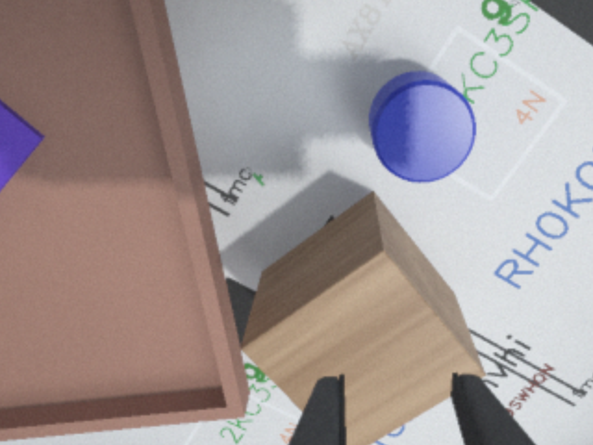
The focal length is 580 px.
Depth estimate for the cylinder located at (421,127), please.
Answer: Approximately 16.8 centimeters
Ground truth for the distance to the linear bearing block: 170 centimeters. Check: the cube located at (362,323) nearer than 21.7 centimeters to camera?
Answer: Yes
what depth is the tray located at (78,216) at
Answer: Approximately 20.9 centimeters
